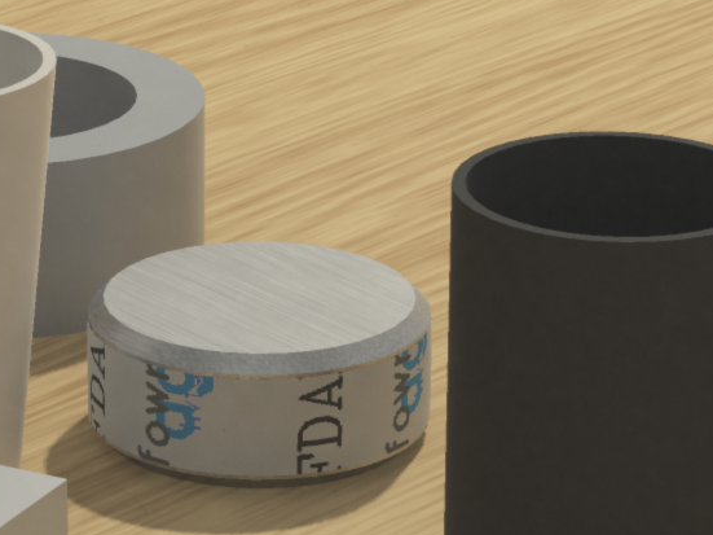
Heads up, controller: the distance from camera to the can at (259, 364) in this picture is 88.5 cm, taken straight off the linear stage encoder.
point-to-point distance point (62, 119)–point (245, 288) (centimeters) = 12.3
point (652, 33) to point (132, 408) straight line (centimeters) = 31
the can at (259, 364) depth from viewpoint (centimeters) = 88.5
